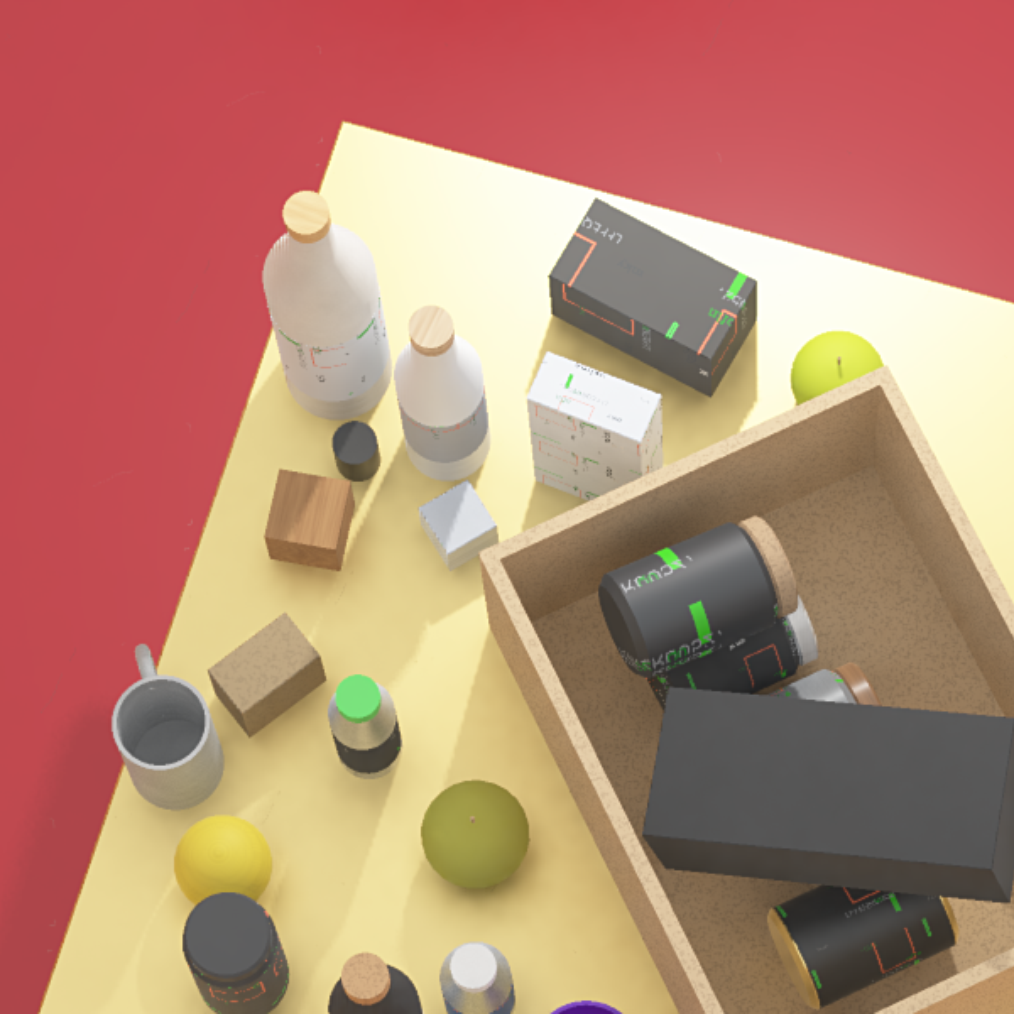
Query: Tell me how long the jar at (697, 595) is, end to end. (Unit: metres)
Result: 0.13 m
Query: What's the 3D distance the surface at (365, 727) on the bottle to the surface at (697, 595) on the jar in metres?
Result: 0.24 m
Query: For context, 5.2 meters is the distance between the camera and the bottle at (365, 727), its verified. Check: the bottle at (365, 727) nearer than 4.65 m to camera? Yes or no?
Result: no
